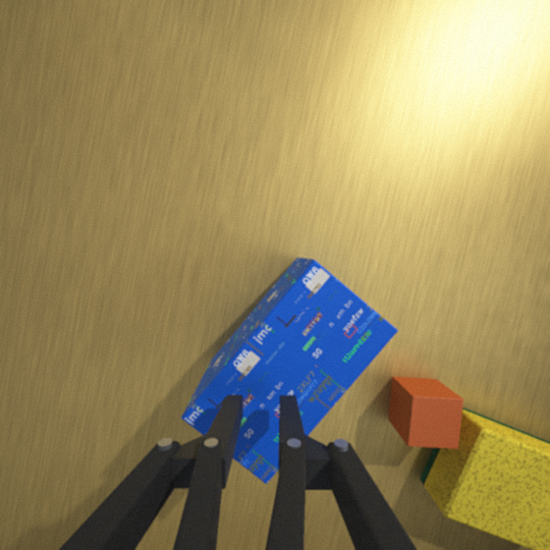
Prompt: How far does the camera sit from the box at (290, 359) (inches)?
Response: 6.1 inches

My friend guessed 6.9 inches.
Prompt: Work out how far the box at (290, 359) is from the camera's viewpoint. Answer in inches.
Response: 6.1 inches

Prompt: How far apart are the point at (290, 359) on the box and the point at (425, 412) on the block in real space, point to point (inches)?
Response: 4.8 inches

